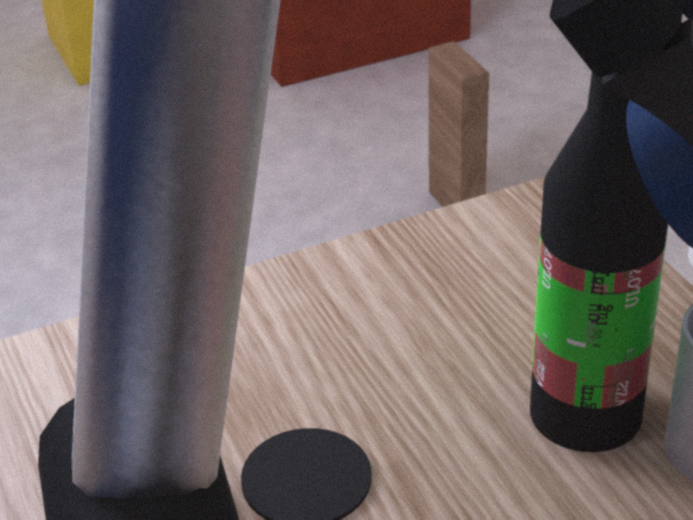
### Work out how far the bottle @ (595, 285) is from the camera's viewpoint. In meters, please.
~0.793 m

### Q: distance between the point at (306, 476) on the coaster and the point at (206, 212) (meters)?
~0.406 m

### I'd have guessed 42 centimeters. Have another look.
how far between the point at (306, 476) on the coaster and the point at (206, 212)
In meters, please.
~0.406 m

